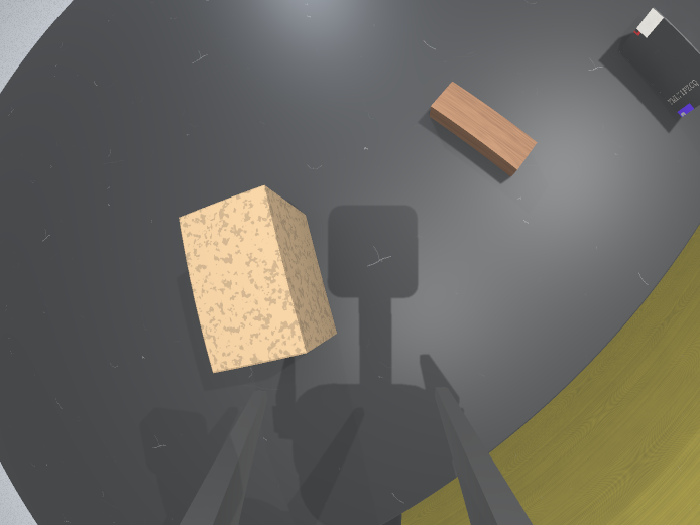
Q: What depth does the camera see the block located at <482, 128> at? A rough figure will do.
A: It's roughly 22 cm from the lens.
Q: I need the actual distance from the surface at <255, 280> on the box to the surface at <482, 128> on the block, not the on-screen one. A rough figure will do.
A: My estimate is 17 cm.
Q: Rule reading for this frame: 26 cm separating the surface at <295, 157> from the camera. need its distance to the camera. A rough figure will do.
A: The answer is 26 cm.
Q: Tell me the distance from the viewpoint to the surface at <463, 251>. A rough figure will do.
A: Depth: 24 cm.
